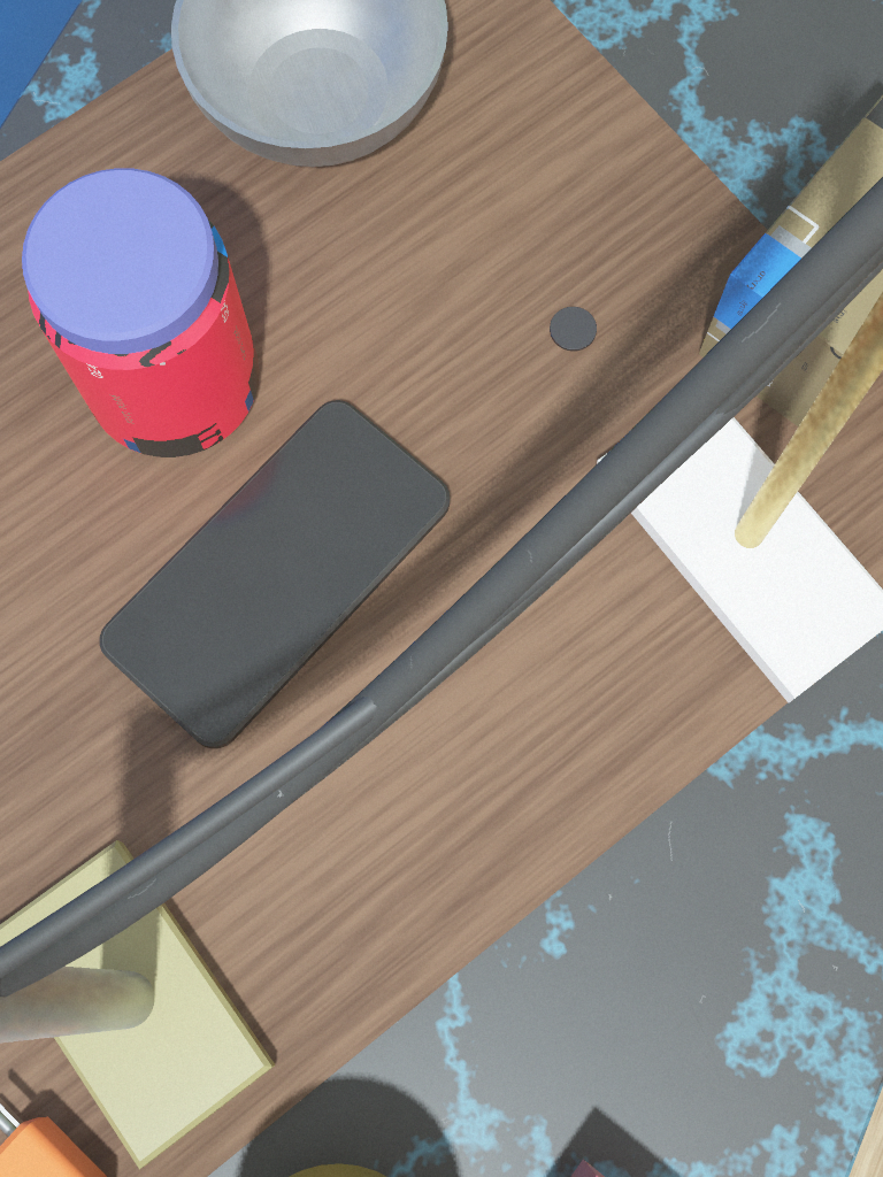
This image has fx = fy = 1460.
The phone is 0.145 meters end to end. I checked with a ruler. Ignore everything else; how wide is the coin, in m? 0.02 meters
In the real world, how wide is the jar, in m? 0.071 meters
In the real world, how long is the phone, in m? 0.145 meters
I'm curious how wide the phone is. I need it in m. 0.07 meters
